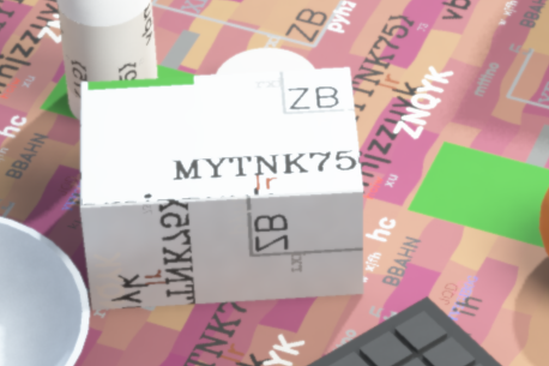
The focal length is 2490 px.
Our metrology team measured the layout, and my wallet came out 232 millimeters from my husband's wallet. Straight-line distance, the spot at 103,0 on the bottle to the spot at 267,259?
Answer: A straight line from the spot at 103,0 on the bottle to the spot at 267,259 would be 145 millimeters long.
